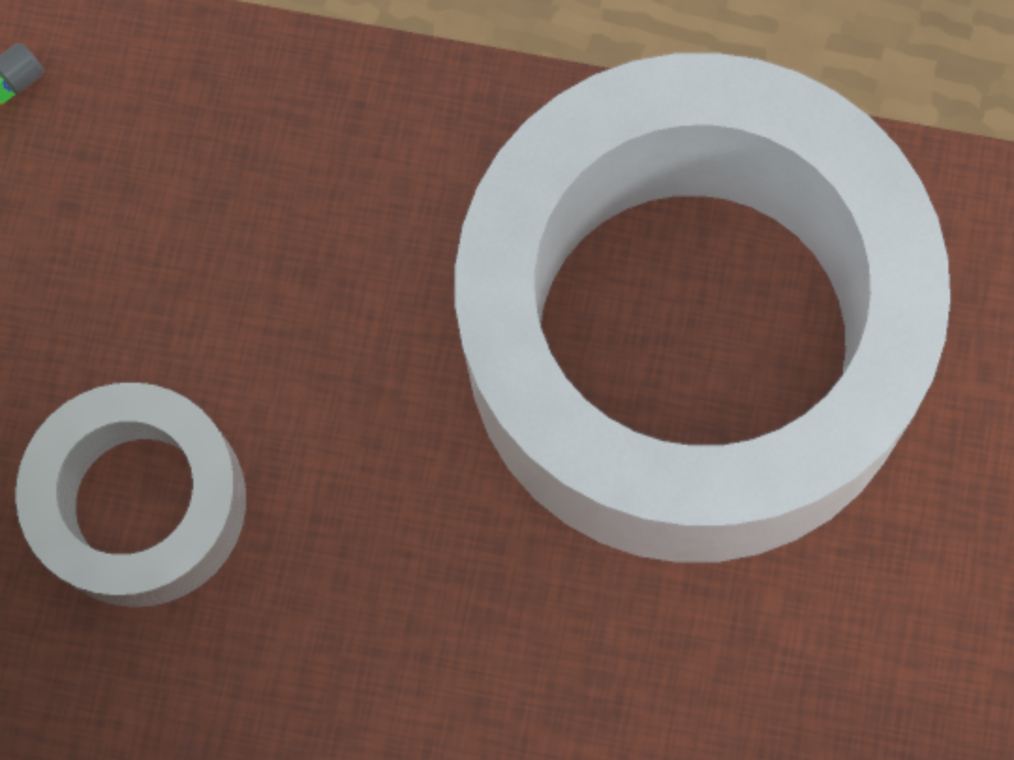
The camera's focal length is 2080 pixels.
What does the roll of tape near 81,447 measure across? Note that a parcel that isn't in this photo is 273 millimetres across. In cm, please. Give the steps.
Distance from the camera: about 48.5 cm
Edges: (47, 565), (214, 426)
Size in pixels = sqrt((214 - 47)^2 + (565 - 426)^2) = 217 px
Physical size = distance from the camera * size in pixels / focal length = 48.5 * 217 / 2080 = 5.1 cm
